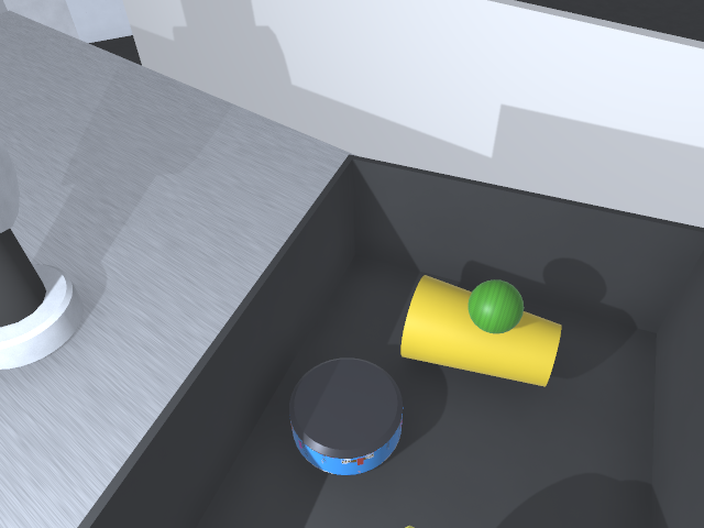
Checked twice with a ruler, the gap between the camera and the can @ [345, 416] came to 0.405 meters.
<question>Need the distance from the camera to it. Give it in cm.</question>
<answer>40.5 cm</answer>
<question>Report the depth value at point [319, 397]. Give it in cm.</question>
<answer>41.7 cm</answer>
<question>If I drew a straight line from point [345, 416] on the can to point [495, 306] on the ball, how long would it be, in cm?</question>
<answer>13.3 cm</answer>
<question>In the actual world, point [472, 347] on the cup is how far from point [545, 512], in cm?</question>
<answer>12.3 cm</answer>
